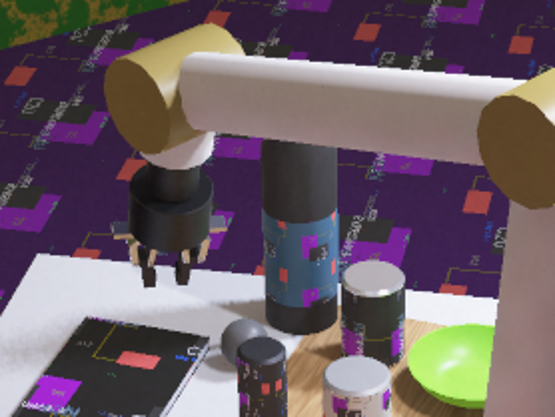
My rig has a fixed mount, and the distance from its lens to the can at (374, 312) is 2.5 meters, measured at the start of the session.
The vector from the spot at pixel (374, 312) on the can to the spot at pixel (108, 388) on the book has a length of 0.31 meters.
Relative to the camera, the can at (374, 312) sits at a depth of 2.5 meters.
